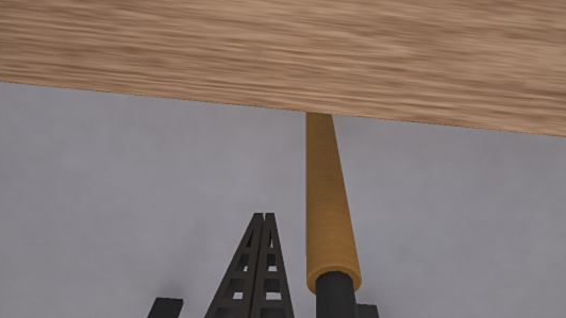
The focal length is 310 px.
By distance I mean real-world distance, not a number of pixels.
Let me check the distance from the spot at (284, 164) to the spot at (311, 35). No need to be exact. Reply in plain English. Straight-line distance, the spot at (284, 164) to the spot at (311, 35): 100 cm.
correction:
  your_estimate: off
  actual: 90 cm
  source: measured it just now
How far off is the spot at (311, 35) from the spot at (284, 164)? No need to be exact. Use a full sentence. The straight-line distance between the spot at (284, 164) and the spot at (311, 35) is 90 cm.
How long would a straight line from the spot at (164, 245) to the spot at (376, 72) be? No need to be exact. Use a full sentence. The direct distance between the spot at (164, 245) and the spot at (376, 72) works out to 139 cm.
